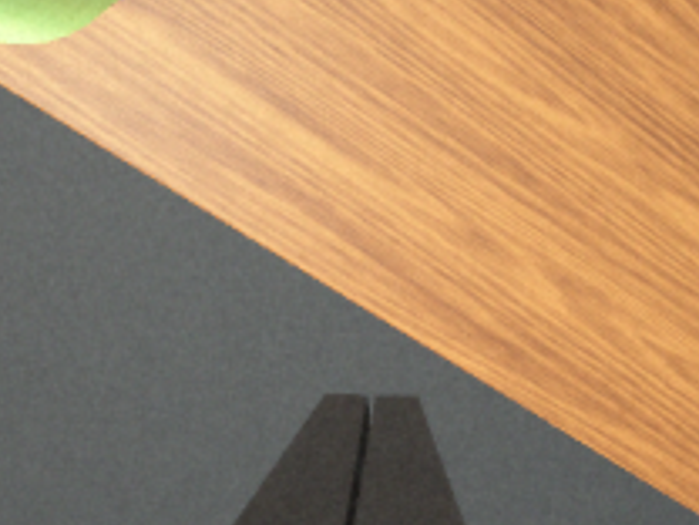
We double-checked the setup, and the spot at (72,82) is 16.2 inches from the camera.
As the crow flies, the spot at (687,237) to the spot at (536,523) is 58.6 inches.
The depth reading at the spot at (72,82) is 16.2 inches.
